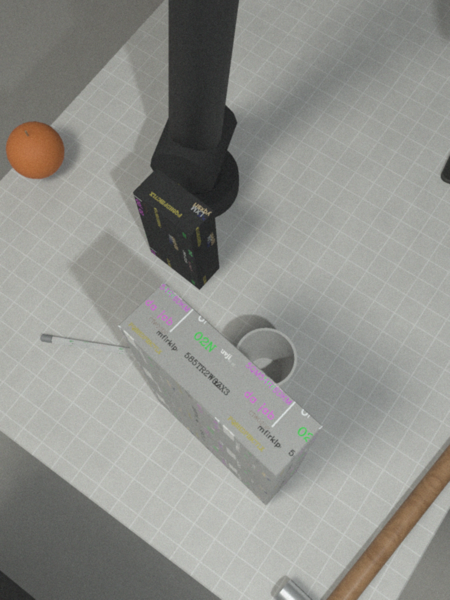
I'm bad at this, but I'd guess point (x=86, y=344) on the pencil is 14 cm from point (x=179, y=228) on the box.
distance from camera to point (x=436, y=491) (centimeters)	79
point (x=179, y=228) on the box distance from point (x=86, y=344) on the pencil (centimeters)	21.4
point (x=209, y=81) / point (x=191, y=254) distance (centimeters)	20.1
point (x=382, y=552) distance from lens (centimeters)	76.7
